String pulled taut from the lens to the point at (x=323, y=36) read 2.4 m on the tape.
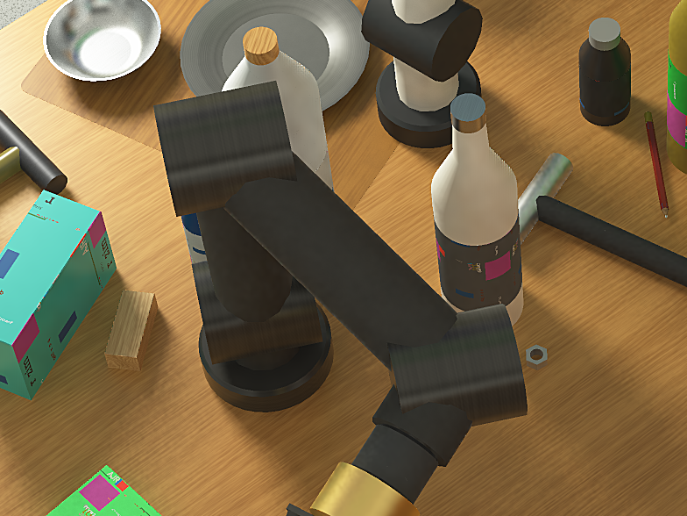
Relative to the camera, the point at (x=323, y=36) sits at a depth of 2.4 m.
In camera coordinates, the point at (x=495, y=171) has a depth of 2.1 m.
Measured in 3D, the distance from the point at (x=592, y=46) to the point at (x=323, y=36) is 0.3 m.
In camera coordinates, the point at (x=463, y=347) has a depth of 1.9 m.
